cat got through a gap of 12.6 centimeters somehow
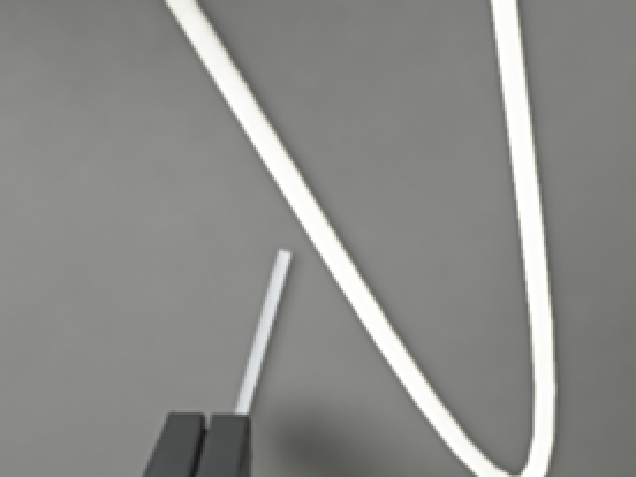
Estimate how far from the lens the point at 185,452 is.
12.3 centimeters
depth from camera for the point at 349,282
15.9 centimeters
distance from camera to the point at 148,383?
16 centimeters
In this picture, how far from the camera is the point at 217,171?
15.2 centimeters
